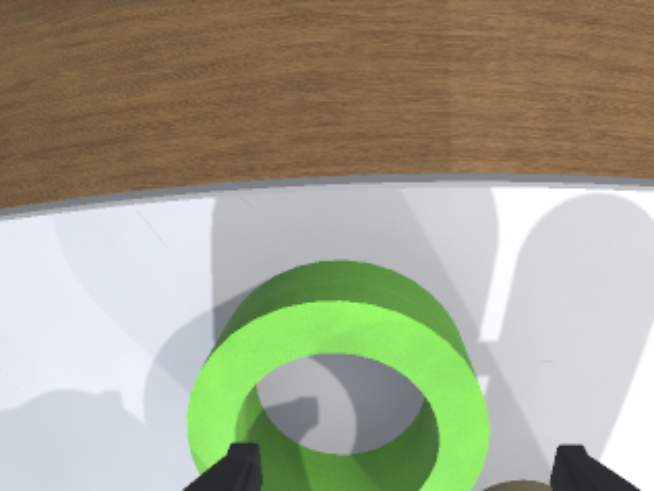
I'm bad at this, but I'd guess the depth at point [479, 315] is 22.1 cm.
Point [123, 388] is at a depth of 25.3 cm.
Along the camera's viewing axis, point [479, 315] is 23.4 cm out.
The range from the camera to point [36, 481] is 27.3 cm.
